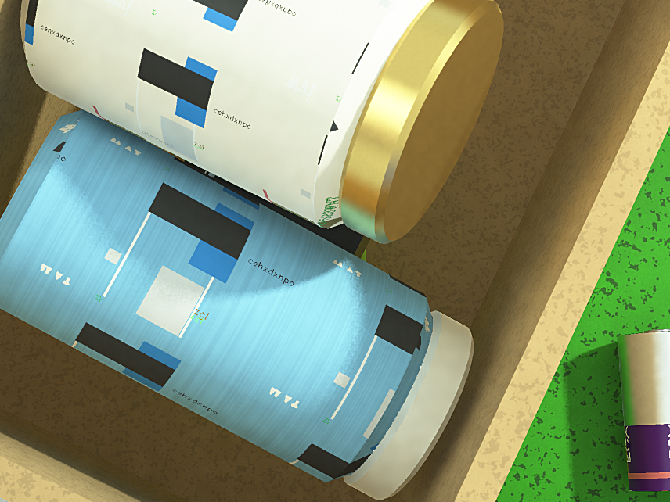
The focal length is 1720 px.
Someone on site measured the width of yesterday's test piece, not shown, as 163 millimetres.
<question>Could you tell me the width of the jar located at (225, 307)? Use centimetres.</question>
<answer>Something like 6.7cm.</answer>
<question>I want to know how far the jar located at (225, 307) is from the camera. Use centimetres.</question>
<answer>It's roughly 51.6cm from the lens.</answer>
